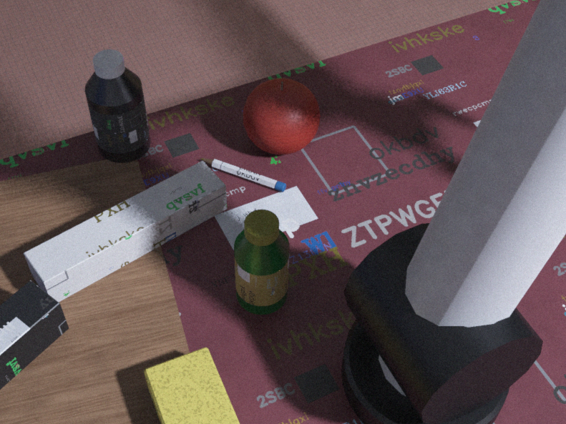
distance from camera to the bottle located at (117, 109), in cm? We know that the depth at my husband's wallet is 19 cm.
Estimated at 80.3 cm.

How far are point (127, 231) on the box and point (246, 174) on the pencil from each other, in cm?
Approximately 15.3 cm.

